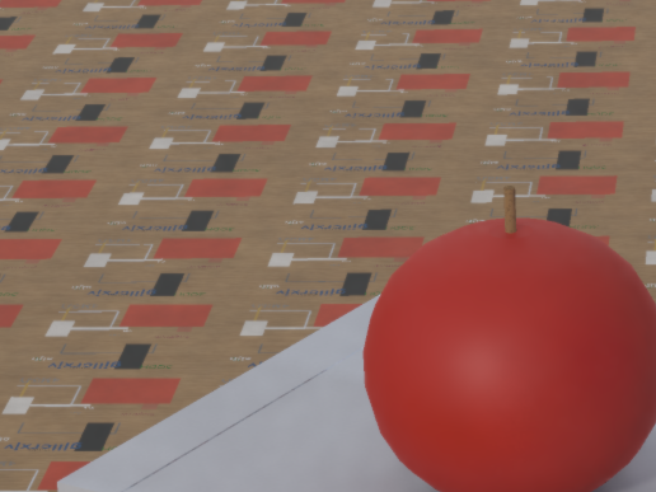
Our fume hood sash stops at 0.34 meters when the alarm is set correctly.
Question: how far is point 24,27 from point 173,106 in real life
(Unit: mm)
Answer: 511 millimetres

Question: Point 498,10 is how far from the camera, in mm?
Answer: 4918 millimetres

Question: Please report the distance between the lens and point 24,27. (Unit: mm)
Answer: 4966 millimetres

